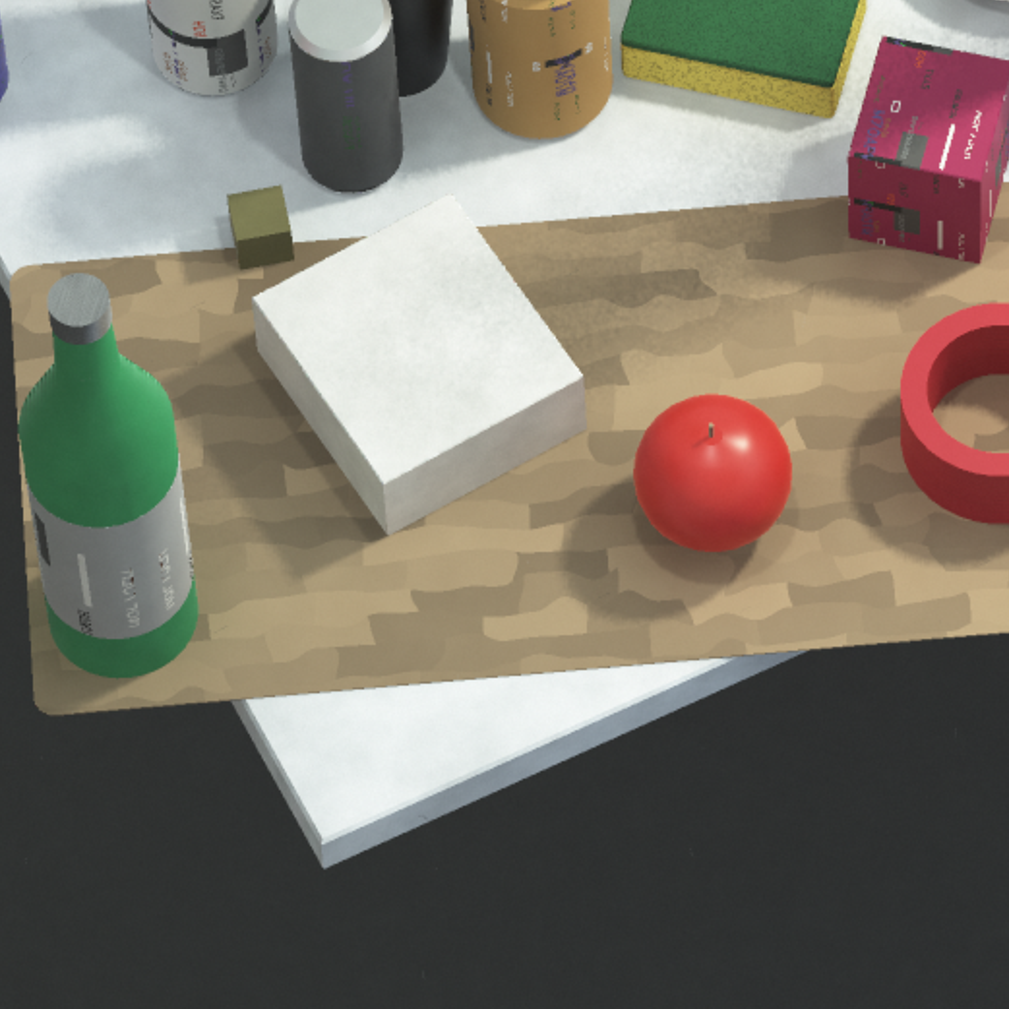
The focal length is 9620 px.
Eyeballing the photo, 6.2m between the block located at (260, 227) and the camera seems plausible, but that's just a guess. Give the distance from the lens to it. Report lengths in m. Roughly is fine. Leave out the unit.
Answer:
4.9
